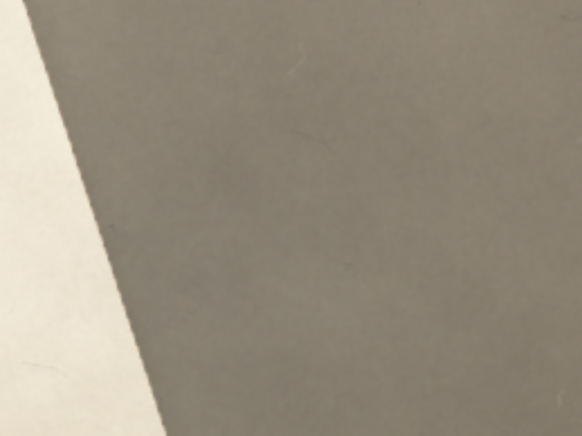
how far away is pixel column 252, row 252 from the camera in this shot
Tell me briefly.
About 7.1 inches.
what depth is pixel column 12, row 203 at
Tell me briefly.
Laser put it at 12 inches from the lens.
It's 12 inches.
